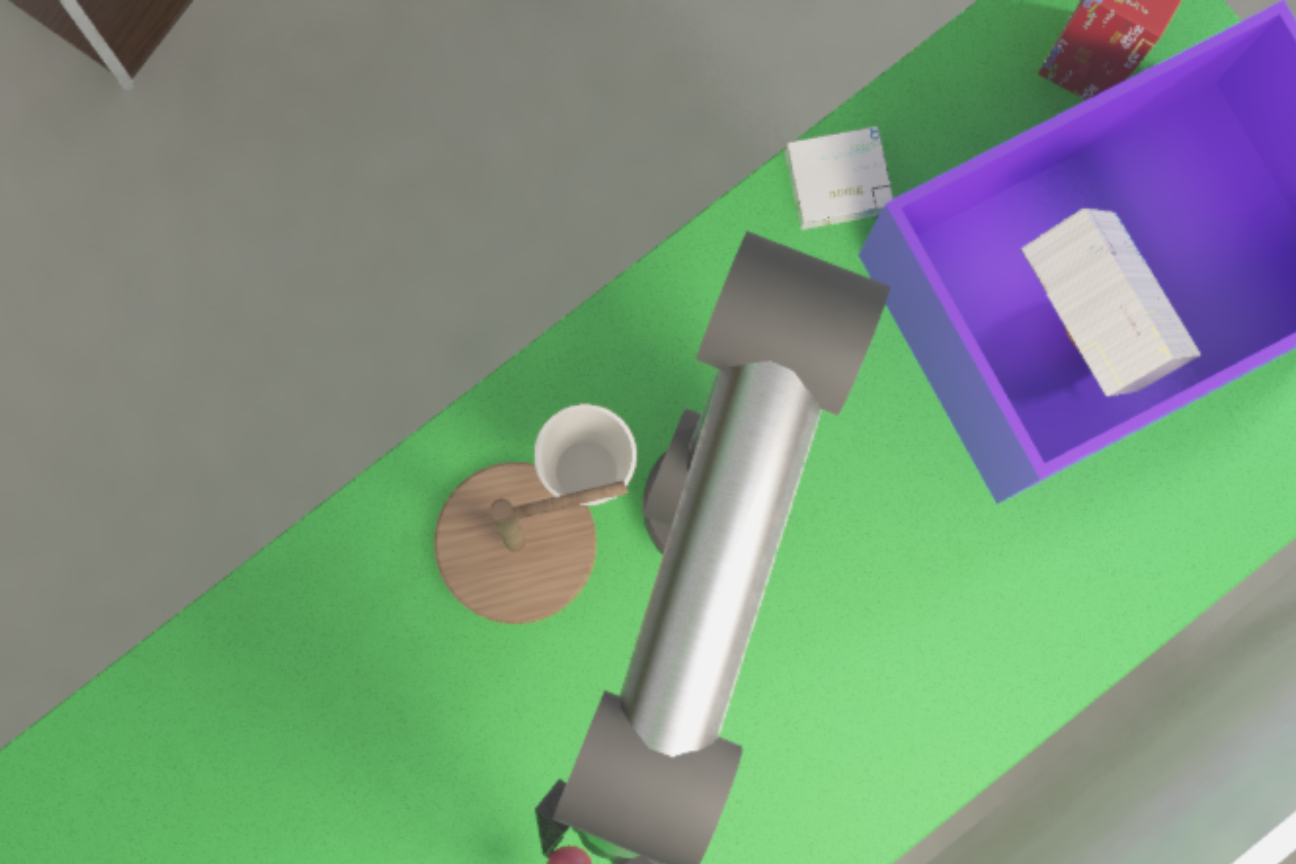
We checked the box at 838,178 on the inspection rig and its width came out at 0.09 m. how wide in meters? 0.09
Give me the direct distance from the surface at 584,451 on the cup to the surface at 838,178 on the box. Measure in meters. 0.37
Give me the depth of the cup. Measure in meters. 1.71
